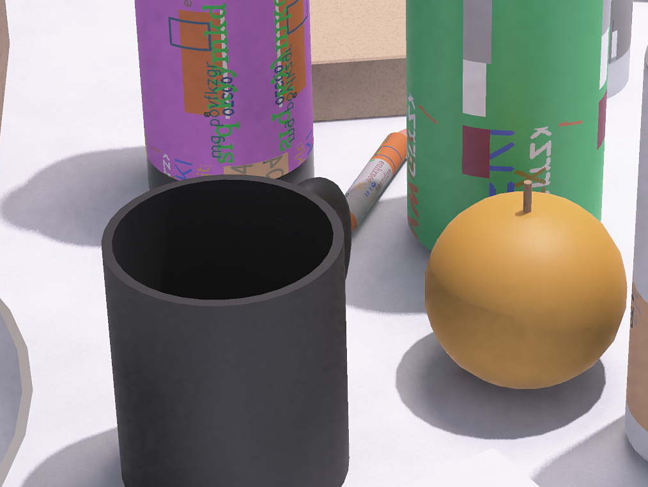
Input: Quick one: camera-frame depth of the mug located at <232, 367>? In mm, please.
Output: About 661 millimetres
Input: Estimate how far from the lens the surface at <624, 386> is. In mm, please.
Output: About 750 millimetres
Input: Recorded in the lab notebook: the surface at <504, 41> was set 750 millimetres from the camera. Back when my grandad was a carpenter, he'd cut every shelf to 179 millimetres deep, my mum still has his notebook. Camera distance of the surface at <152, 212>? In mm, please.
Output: About 702 millimetres
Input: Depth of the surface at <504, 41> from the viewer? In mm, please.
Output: 750 millimetres
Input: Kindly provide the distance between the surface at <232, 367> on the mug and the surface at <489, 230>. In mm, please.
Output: About 105 millimetres
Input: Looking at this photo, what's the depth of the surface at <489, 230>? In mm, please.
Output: About 725 millimetres
